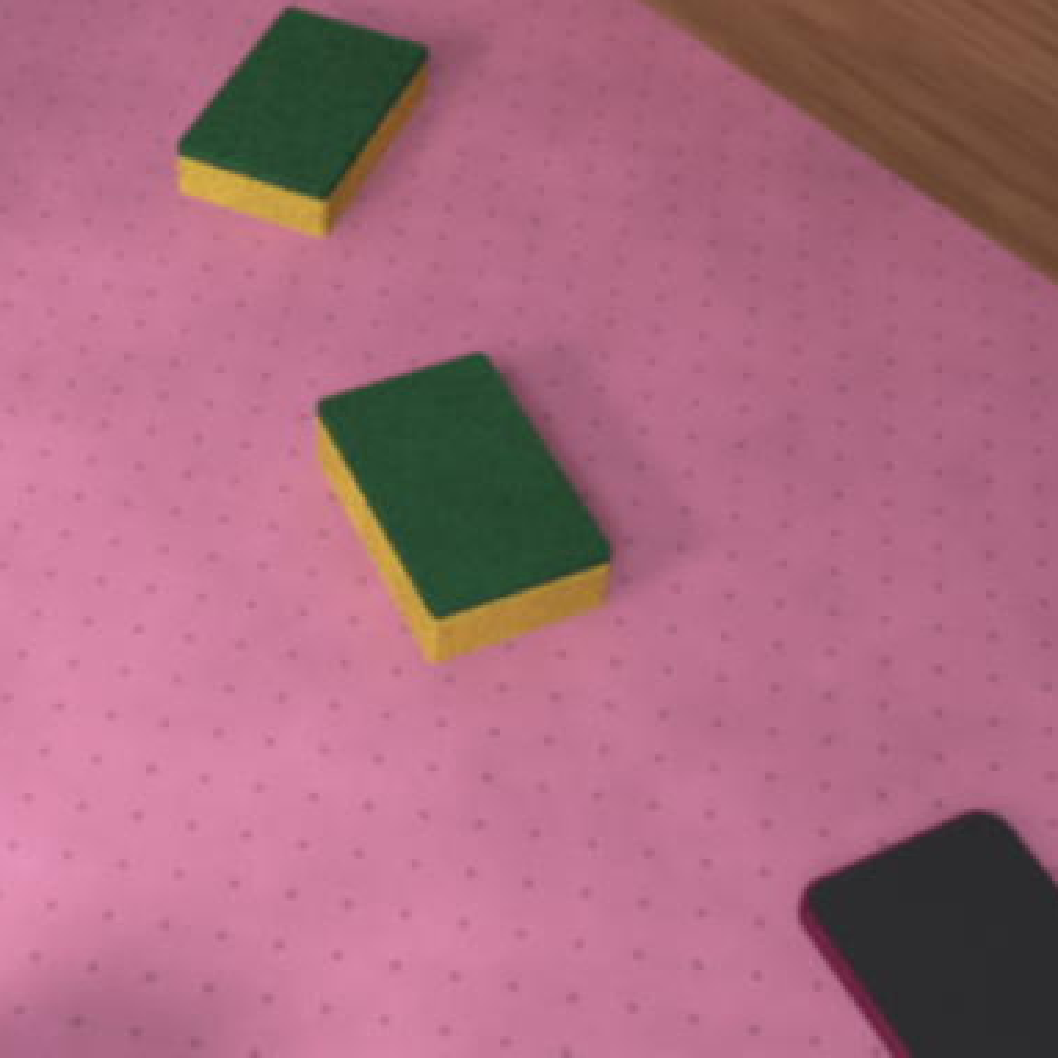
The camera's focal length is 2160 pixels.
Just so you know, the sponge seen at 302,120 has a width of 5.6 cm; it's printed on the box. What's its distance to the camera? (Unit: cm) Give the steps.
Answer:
Actual span = 5.6 cm (as stated)
Edges: (236, 72), (372, 167)
Span in the image = √((372 − 236)² + (167 − 72)²) = 166 px
Distance = focal length × actual span / span in the image = 2160 × 5.6 / 166 = 72.9 cm
